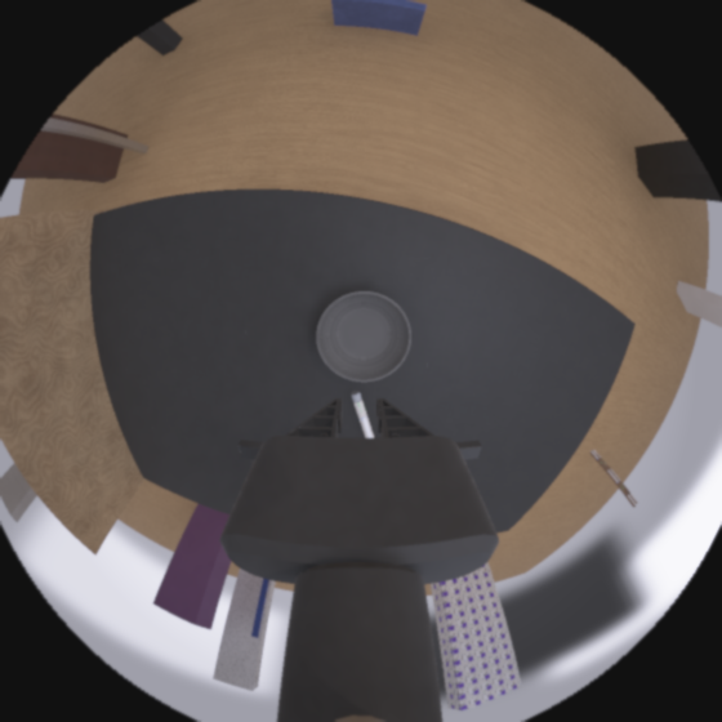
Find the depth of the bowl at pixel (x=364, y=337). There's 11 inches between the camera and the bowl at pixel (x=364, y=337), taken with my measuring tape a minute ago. The answer is 11 inches.
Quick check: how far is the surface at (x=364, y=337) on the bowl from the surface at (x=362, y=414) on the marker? It comes to 4 inches.
